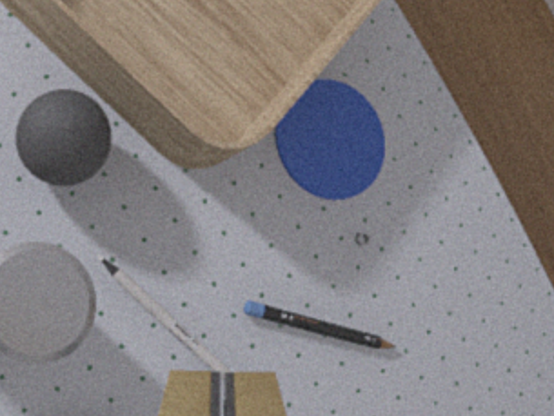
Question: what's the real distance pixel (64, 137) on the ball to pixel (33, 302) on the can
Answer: About 12.2 cm.

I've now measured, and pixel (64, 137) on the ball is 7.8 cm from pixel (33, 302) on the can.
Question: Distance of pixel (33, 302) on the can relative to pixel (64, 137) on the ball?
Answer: 7.8 cm.

